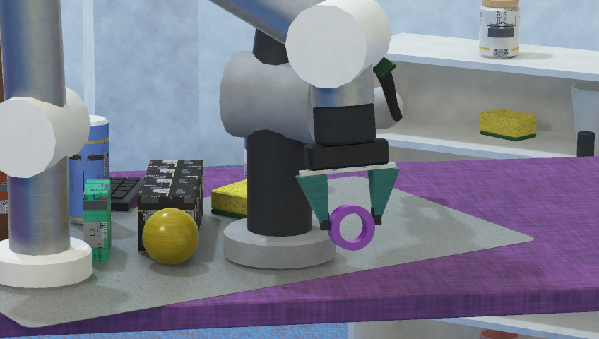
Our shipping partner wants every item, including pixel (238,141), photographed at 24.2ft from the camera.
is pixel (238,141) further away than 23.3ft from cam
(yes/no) No
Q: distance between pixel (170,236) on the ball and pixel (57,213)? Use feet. About 0.5ft
